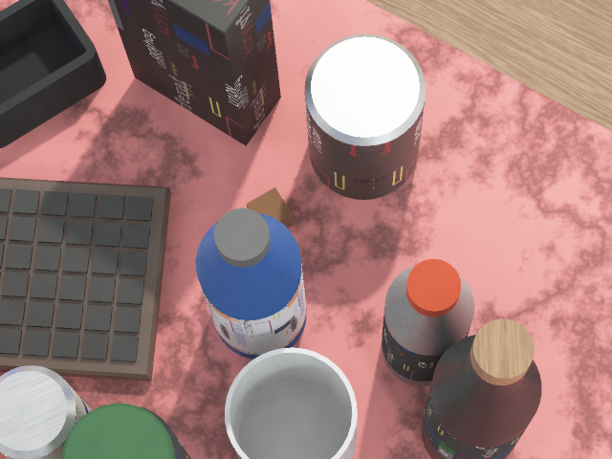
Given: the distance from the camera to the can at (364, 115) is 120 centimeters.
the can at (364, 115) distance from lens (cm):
120
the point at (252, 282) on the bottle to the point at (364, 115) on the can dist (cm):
18
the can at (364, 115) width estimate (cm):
9
